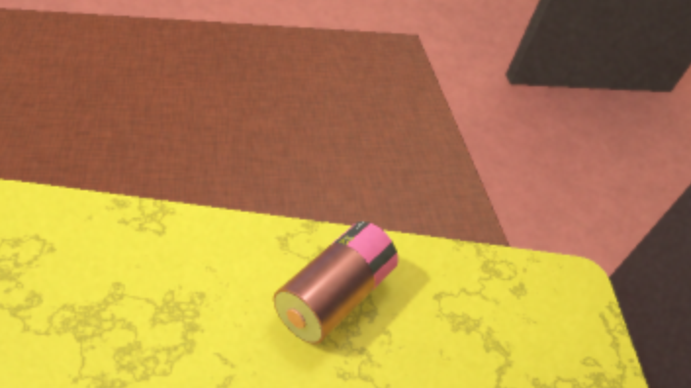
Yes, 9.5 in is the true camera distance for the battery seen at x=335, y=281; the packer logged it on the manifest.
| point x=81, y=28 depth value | 14.9 in. |
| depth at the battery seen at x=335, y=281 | 9.5 in. |
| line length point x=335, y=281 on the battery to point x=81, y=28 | 10.3 in. |
